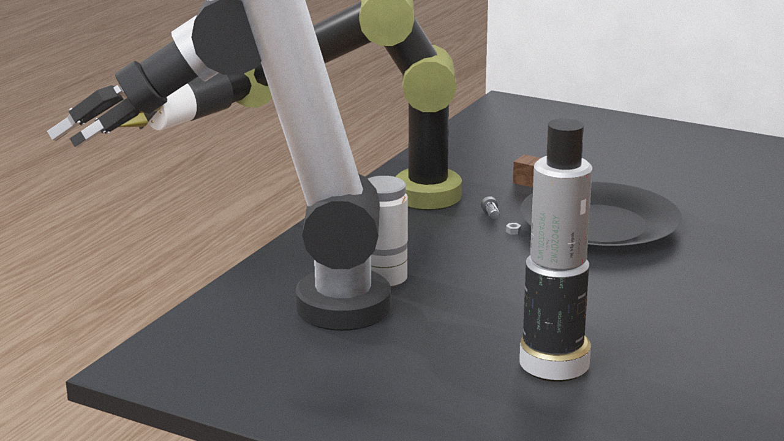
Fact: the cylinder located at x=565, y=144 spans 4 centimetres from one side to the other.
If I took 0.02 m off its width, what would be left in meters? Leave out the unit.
0.02
